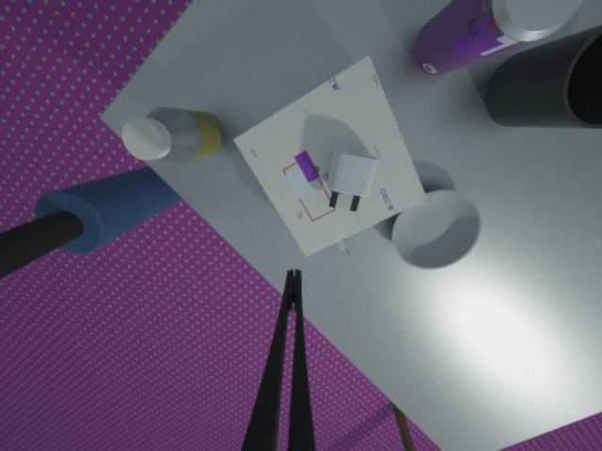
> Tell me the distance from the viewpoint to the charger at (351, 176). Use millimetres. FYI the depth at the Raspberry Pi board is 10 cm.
239
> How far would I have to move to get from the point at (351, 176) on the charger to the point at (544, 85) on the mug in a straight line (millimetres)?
170
